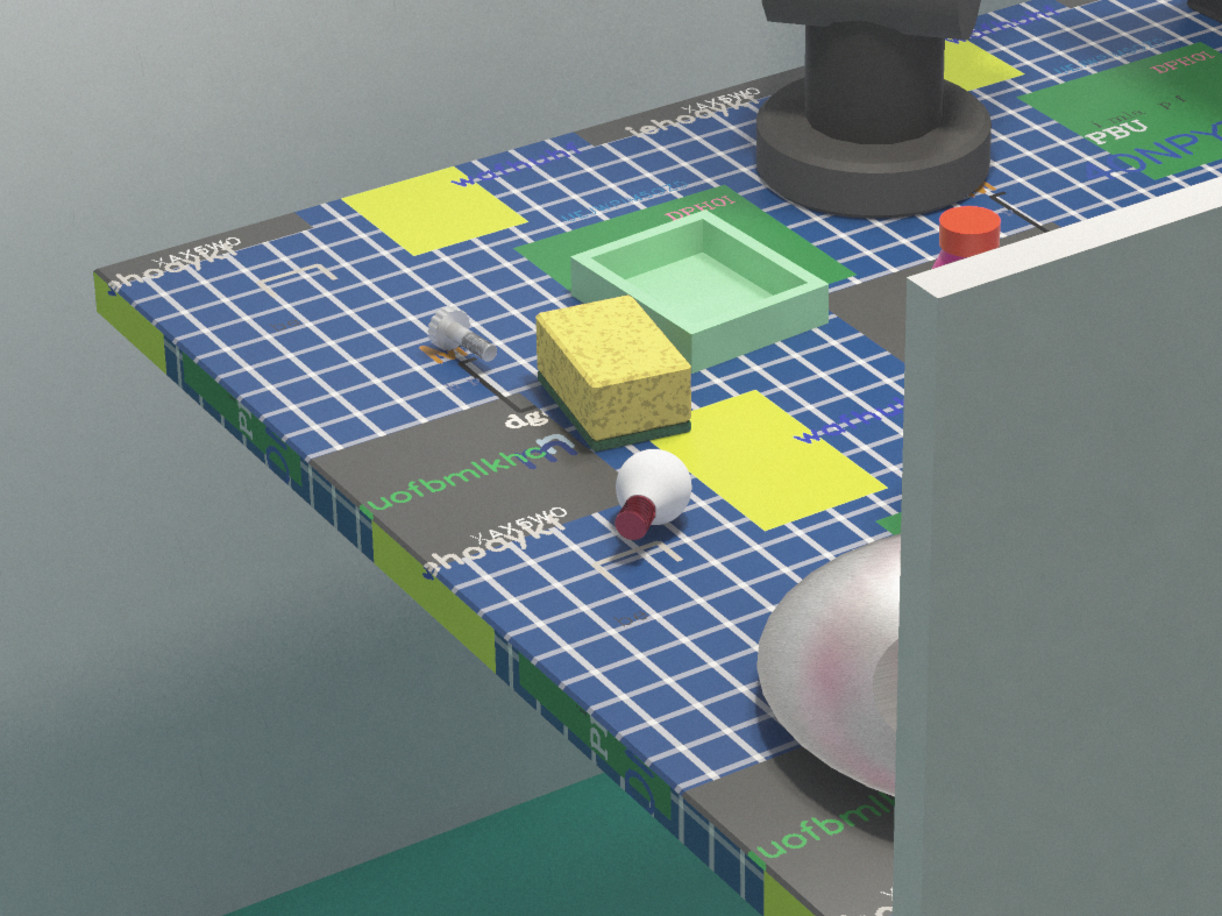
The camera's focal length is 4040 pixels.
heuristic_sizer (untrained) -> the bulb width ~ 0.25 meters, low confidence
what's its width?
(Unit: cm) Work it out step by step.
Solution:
Distance from the camera ≈ 201.6 cm
Edges: (617, 493), (689, 495)
Size in pixels = sqrt((689 - 617)^2 + (495 - 493)^2) = 72 px
Real size = distance from the camera * size in pixels / focal length = 201.6 * 72 / 4040 = 3.6 cm
